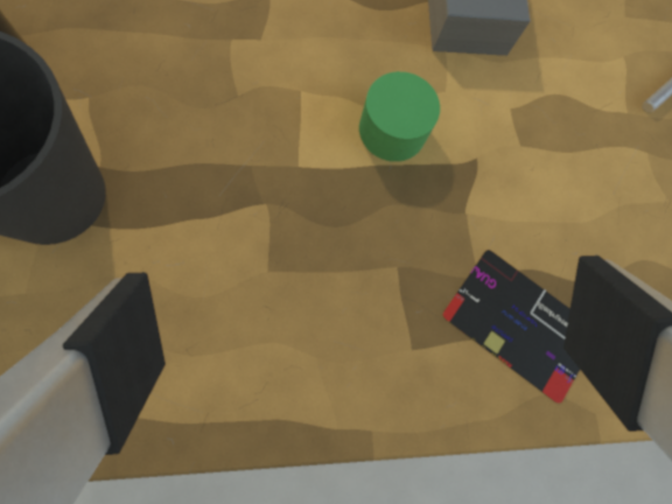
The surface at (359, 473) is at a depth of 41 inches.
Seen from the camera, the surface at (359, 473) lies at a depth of 41 inches.
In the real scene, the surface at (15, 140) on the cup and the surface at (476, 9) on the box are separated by 11 inches, point to point.
